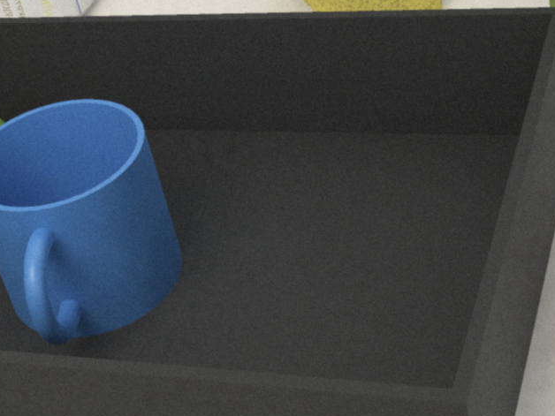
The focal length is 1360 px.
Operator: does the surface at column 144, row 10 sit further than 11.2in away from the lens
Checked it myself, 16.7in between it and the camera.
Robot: Yes.
